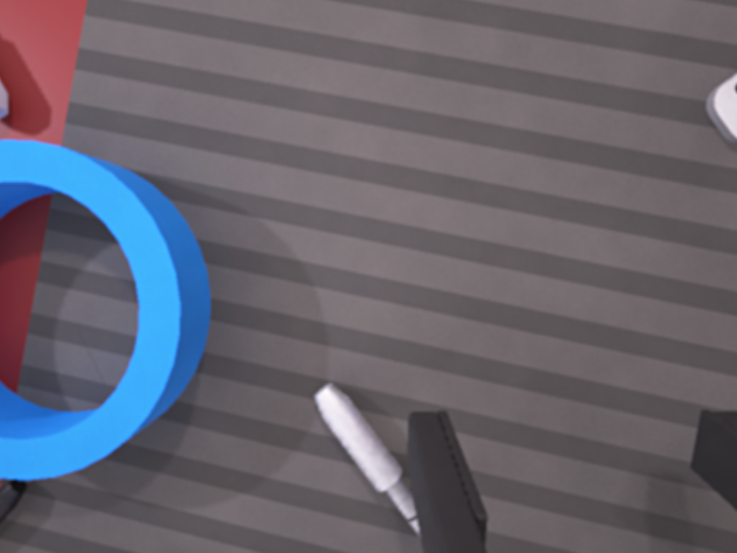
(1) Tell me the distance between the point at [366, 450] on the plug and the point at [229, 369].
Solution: around 5.2 centimeters
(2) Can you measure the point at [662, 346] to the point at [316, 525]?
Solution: around 12.5 centimeters
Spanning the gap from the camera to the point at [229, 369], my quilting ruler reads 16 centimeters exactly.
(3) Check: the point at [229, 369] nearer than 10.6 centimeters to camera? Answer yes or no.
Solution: no
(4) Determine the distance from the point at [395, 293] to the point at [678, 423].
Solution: around 9.7 centimeters
